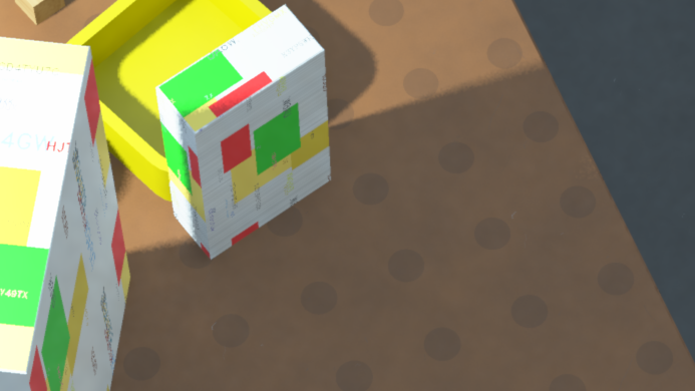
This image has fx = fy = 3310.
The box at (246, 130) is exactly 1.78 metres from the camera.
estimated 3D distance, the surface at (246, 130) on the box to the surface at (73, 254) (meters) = 0.16
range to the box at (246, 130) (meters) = 1.78
